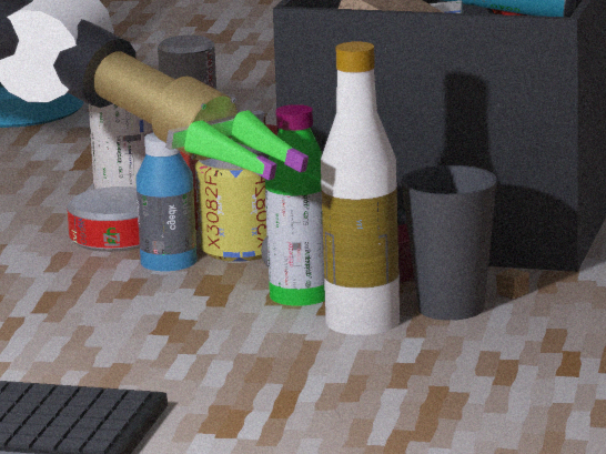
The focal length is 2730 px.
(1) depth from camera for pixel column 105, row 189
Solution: 8 feet
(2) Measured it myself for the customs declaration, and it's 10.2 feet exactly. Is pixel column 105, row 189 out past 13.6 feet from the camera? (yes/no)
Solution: No
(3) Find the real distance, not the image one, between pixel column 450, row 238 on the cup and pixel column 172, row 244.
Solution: 1.2 feet
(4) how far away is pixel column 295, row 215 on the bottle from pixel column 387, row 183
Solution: 0.4 feet
